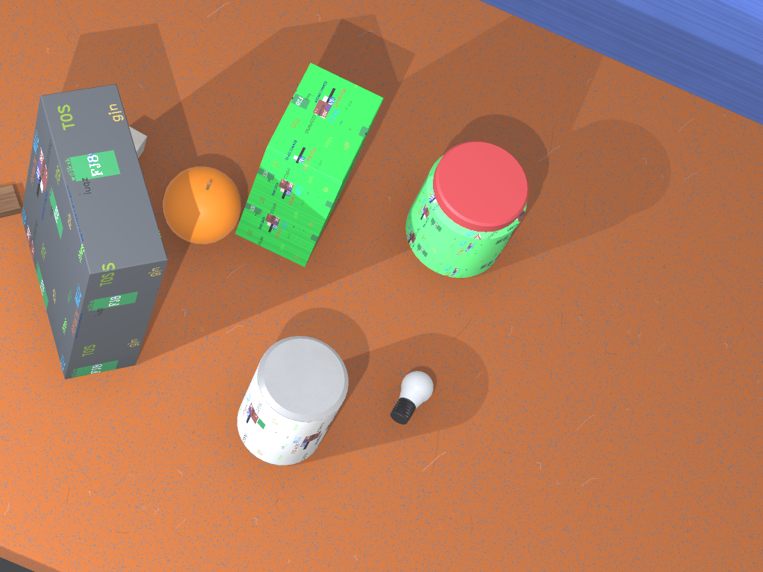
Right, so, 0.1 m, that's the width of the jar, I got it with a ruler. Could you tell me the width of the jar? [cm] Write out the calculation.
Physical size = 10.0 cm (your figure)
There's nothing to calculate: the width is 10.0 cm.
